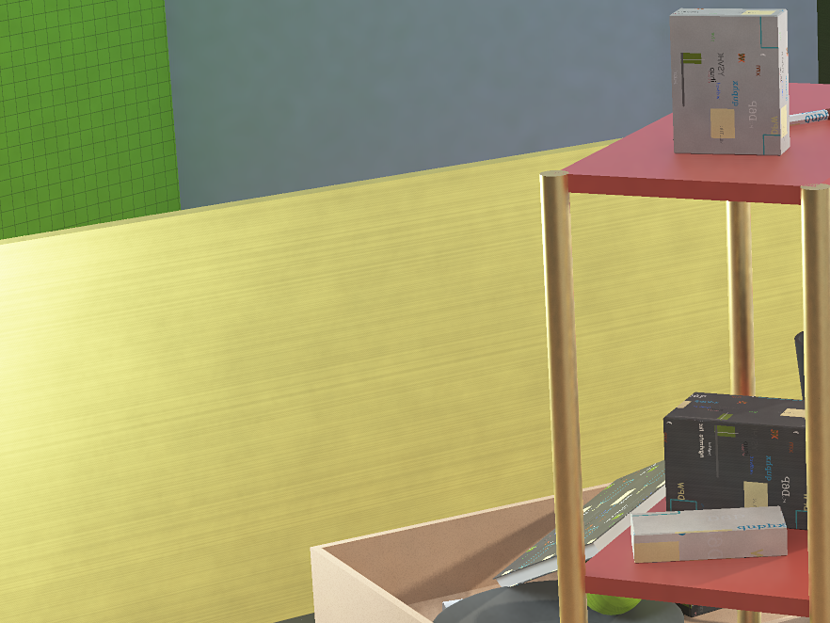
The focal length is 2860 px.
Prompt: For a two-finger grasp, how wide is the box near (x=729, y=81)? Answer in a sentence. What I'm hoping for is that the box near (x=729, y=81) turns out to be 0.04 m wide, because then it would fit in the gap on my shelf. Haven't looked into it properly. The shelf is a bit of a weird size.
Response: The width of the box near (x=729, y=81) is 0.08 m.

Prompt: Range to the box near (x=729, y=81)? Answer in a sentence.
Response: The z-distance from the camera to the box near (x=729, y=81) is 1.82 m.

